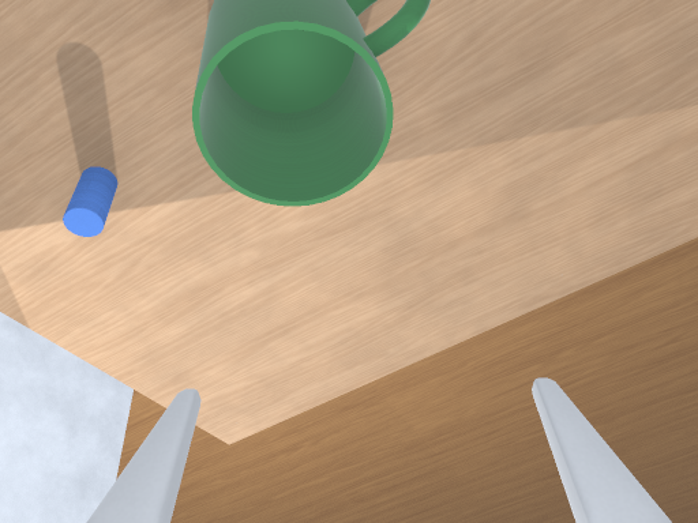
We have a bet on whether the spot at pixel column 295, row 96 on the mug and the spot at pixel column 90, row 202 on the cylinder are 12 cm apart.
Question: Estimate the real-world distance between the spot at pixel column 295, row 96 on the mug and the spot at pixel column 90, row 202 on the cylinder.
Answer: 13.7 cm

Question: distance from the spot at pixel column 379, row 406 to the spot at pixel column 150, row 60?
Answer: 181.4 cm

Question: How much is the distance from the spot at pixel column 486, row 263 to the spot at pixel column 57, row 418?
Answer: 53.8 cm

